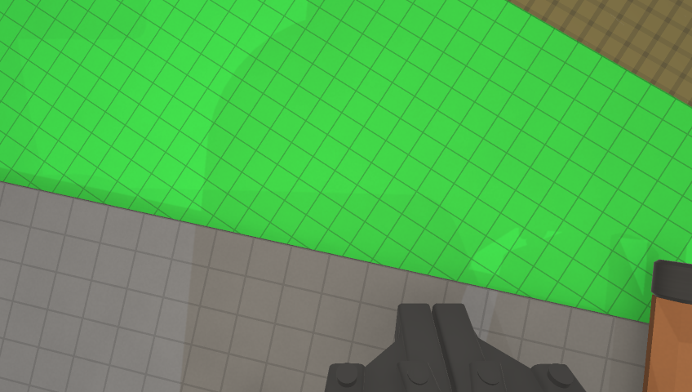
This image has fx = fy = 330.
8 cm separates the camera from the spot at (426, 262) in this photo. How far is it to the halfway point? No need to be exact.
4 cm
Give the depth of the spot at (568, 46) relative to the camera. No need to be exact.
Approximately 8 cm
